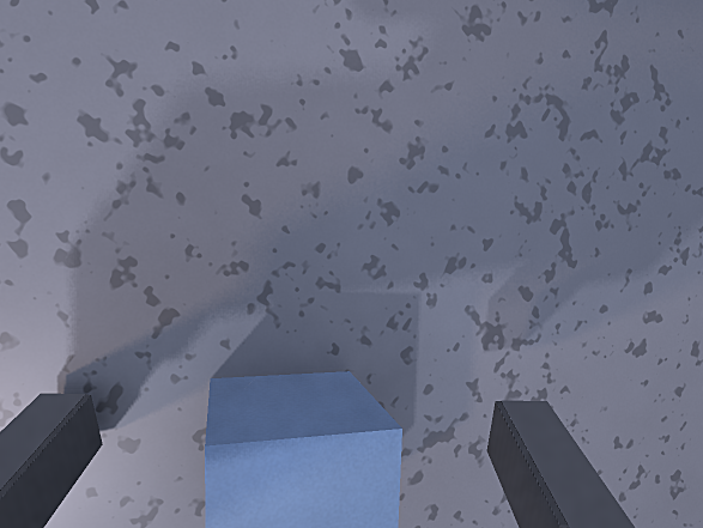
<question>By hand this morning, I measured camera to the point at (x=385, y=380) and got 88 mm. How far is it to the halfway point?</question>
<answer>44 mm.</answer>
